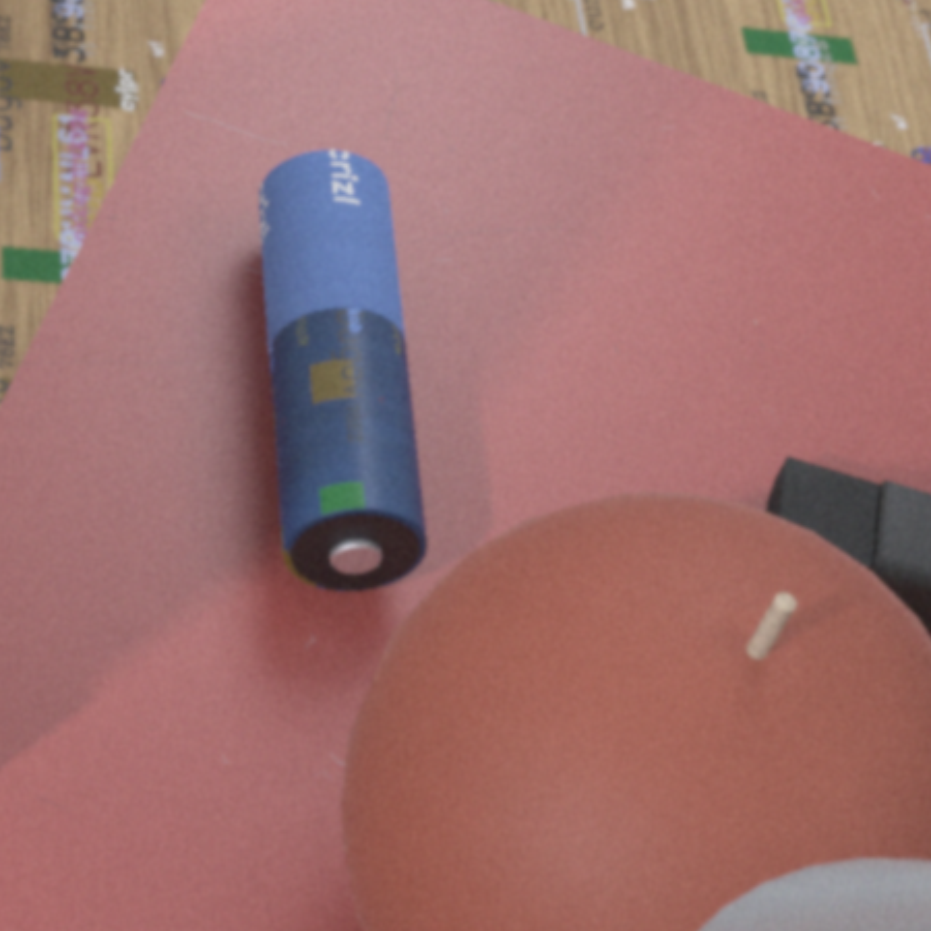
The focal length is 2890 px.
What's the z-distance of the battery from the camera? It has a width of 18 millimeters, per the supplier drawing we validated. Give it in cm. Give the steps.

Actual span = 1.8 cm, as given
Edges: (272, 378), (406, 363)
Span in pixels = sqrt((406 - 272)^2 + (378 - 363)^2) = 135 px
Depth = focal length * actual span / span in pixels = 2890 * 1.8 / 135 = 38.5 cm
